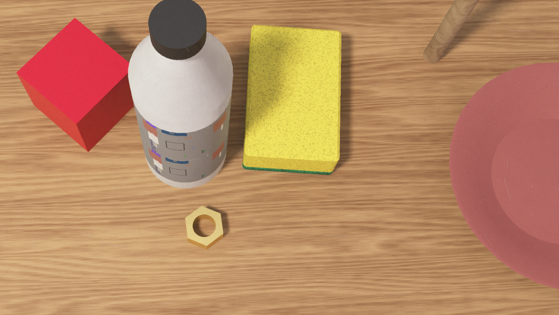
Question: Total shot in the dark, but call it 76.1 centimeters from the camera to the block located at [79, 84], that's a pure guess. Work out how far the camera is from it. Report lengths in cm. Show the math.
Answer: True span ≈ 7.8 cm
Opposite edges: (44, 46), (118, 121)
Span in pixels = √((118 - 44)² + (121 - 46)²) = 105 px
Focal length ≈ 760 px
Distance from the camera = focal length × true span / span in pixels = 760 × 7.8 / 105 = 56.5 cm
